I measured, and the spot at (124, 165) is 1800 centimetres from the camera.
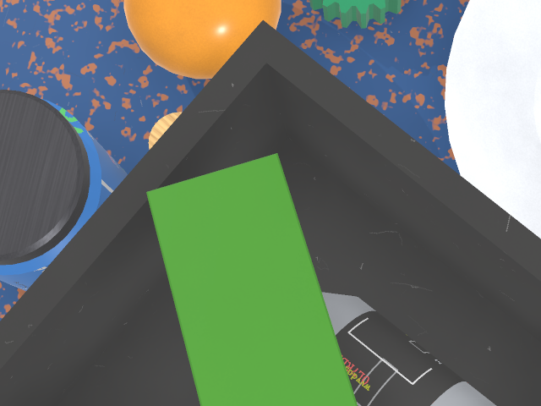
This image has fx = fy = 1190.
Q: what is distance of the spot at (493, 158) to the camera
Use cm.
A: 55 centimetres
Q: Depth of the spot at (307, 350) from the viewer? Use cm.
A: 40 centimetres
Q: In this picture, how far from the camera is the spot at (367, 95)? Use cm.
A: 58 centimetres
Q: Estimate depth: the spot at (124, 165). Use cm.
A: 1800 centimetres can't be right. It looks like about 58 centimetres.
